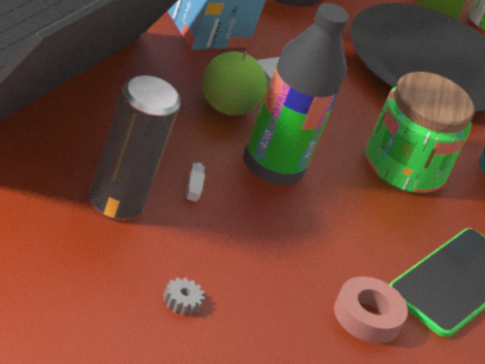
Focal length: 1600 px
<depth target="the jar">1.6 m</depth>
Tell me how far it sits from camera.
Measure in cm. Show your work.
Distance = 160.0 cm, as given
Answer: 160.0 cm
